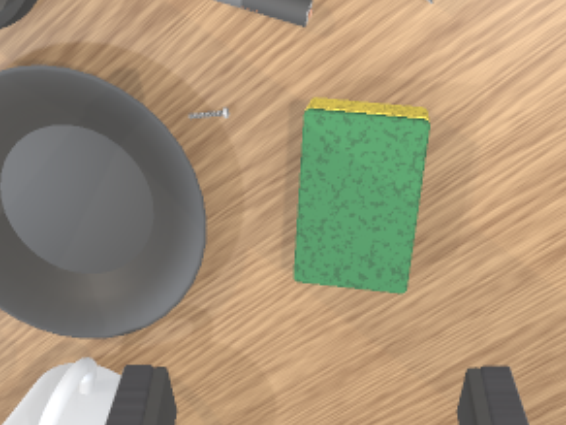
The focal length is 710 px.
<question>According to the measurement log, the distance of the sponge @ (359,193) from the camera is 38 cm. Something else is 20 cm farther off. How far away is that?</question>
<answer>58 cm</answer>
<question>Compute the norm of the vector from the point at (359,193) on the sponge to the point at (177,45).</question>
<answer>12.9 cm</answer>
